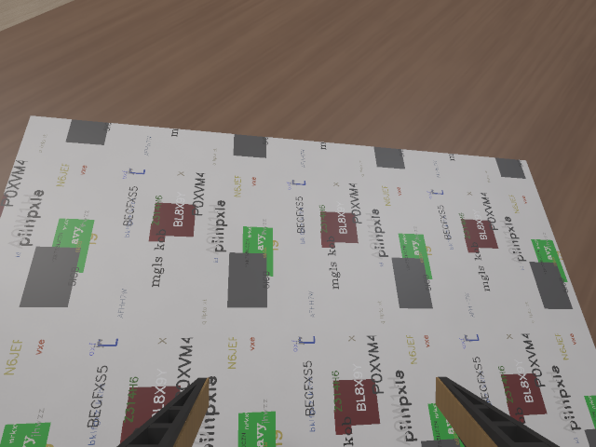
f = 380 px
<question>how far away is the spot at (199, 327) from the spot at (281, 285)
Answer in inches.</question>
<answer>Roughly 1.6 inches.</answer>
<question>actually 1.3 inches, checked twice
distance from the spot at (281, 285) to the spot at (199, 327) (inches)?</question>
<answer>1.3 inches.</answer>
